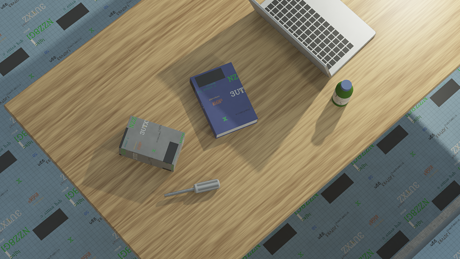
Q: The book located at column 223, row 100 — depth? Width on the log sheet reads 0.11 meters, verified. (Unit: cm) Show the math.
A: Actual size ≈ 11.0 cm (your figure)
Opposite edges: (202, 109), (244, 90)
Size in the image = √((244 − 202)² + (109 − 90)²) = 46 px
Focal length ≈ 1120 px
Depth = focal length × actual size / size in the image = 1120 × 11.0 / 46 = 267.8 cm
